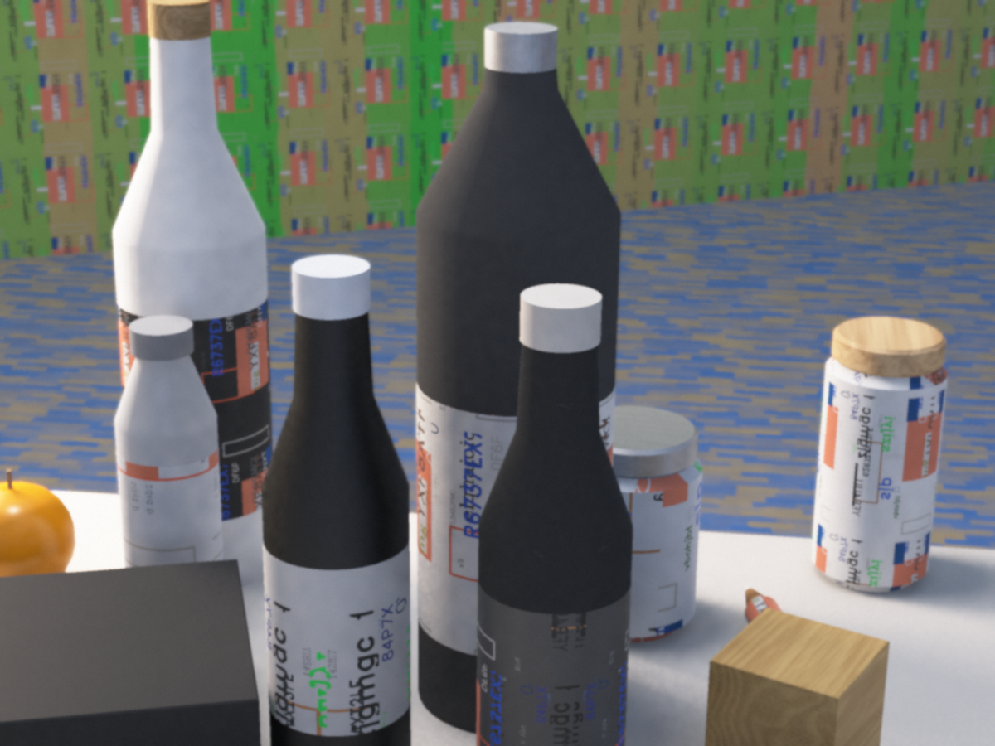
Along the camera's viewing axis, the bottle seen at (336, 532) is 0.71 m out.
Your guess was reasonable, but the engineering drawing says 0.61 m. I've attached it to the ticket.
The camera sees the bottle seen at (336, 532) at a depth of 0.61 m.
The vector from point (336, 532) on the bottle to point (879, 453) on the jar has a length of 0.29 m.
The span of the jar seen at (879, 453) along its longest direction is 0.12 m.
